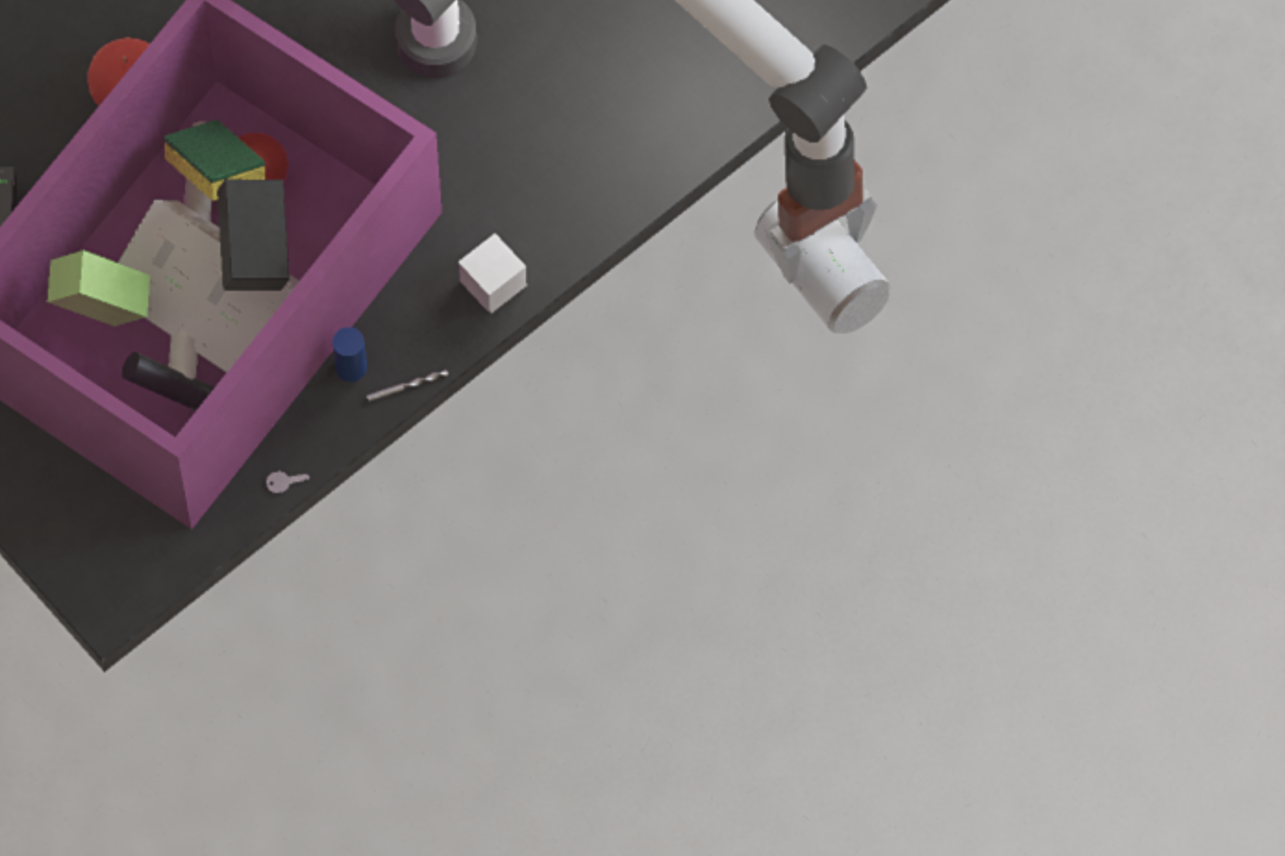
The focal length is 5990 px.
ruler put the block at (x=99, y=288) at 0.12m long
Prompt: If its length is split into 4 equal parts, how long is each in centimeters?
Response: 3 cm

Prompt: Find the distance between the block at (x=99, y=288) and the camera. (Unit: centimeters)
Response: ~694 cm

